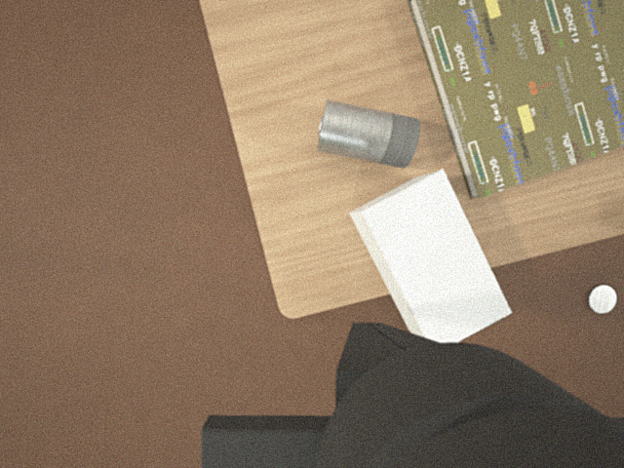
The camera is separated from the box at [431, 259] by 18.6 cm.
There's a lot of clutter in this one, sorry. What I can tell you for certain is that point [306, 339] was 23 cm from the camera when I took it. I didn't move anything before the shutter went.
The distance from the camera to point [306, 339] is 23 cm.
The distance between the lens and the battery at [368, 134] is 19 cm.
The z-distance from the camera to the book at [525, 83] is 21.3 cm.
